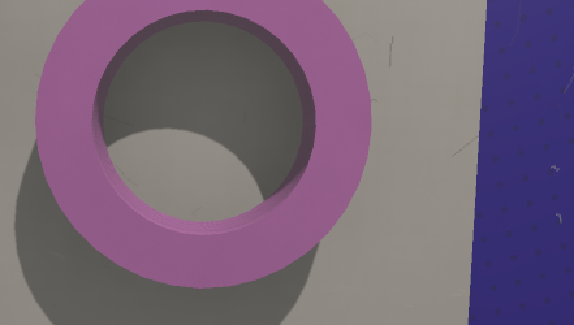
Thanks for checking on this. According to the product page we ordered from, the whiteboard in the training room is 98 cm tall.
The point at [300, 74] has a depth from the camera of 21 cm.
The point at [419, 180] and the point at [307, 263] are 5 cm apart.
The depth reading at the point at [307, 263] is 23 cm.
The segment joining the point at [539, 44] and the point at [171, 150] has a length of 15 cm.
